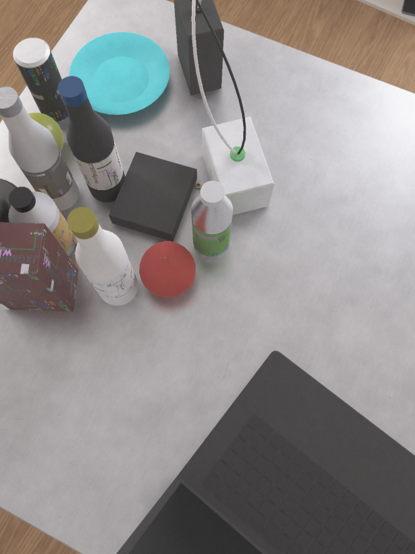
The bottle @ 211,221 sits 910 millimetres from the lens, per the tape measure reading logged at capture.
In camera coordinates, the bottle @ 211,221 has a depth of 910 millimetres.
